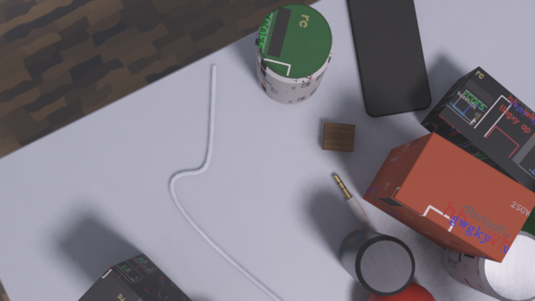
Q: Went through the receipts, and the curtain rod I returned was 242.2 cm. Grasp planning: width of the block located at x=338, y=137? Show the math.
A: Depth: about 66.9 cm
Opposite edges: (323, 135), (354, 138)
Span in the image = sqrt((354 - 323)^2 + (138 - 135)^2) = 31 px
Focal length: about 620 px
Actual span = depth * span in the image / focal length = 66.9 * 31 / 620 = 3.3 cm
